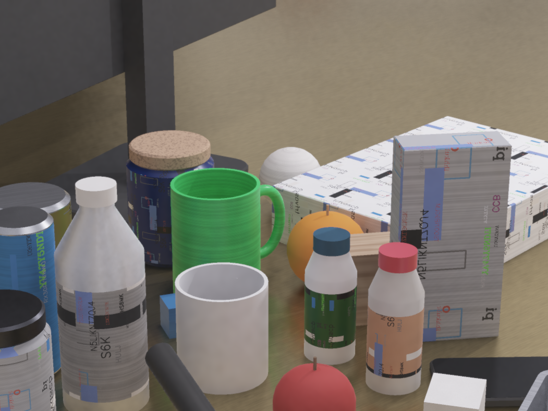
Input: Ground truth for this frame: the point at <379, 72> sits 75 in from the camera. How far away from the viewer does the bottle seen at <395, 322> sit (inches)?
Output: 41.1 in
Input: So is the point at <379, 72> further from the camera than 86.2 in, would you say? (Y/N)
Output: N
